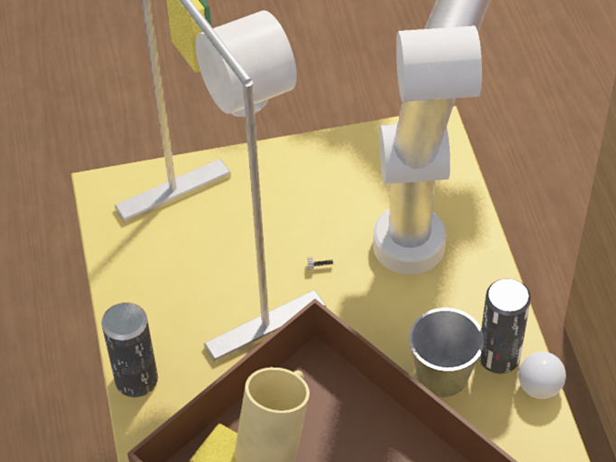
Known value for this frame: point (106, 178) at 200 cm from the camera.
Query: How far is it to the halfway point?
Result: Going by the figure you gave, it's 100 cm.
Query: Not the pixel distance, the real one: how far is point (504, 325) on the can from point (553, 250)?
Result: I get 101 cm.
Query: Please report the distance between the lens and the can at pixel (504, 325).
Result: Depth: 171 cm.
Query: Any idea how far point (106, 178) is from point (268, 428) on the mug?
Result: I get 53 cm.
